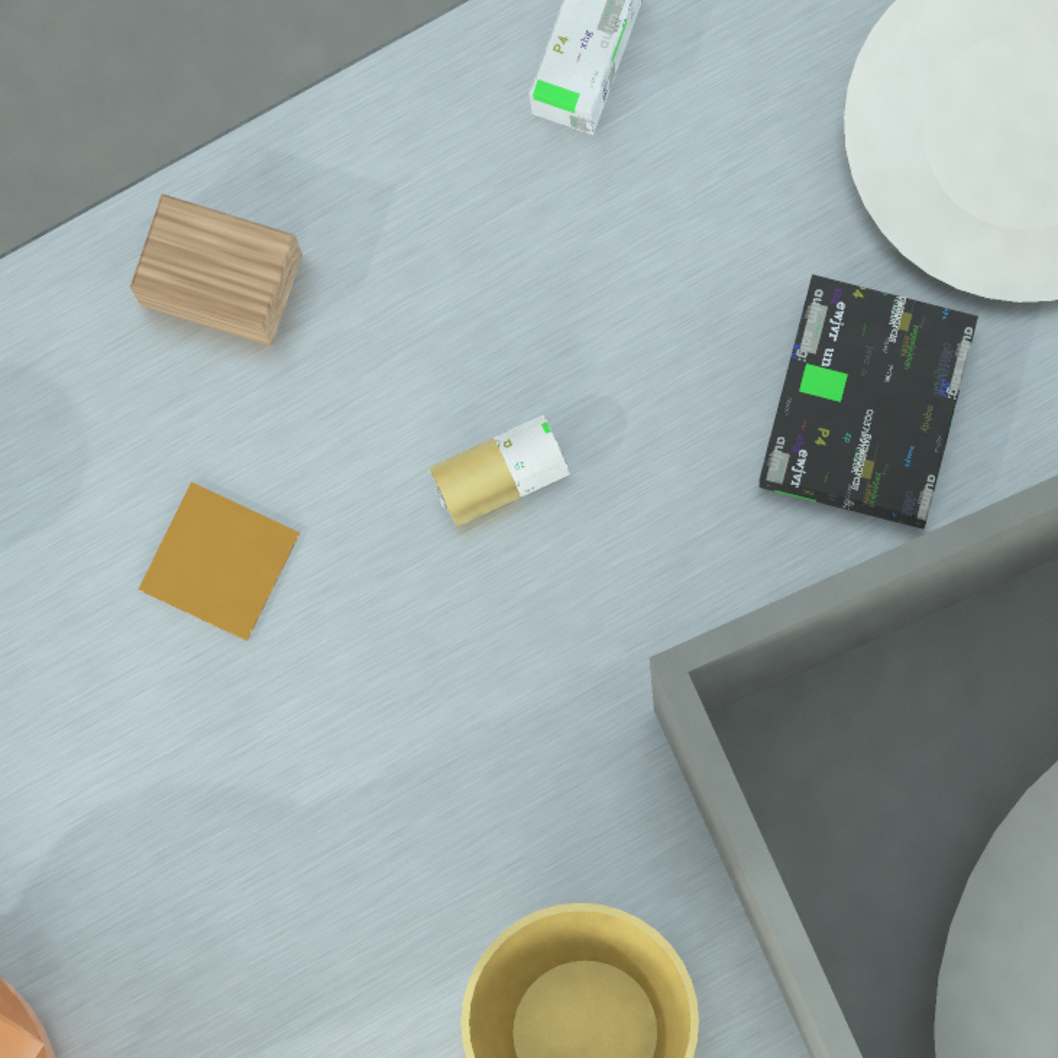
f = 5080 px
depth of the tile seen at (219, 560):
6.6 ft
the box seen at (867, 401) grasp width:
0.2 ft
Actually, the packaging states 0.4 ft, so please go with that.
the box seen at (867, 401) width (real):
0.4 ft
